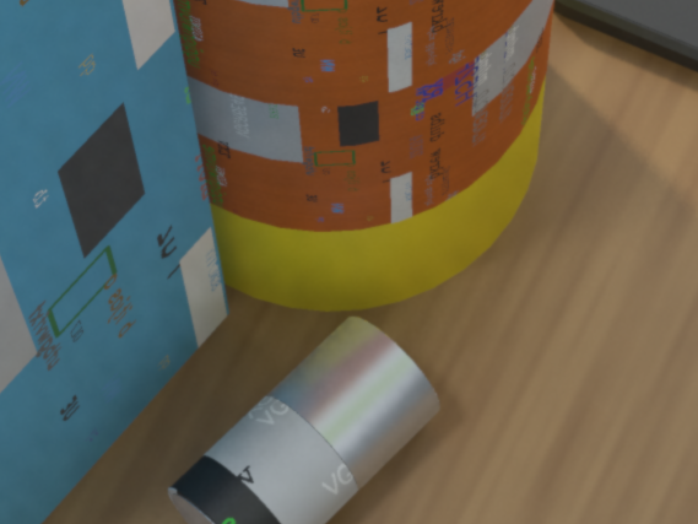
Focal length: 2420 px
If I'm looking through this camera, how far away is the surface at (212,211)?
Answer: 47.2 centimeters
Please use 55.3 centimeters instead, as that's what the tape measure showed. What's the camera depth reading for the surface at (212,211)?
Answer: 55.3 centimeters
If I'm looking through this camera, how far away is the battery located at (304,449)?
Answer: 54.2 centimeters
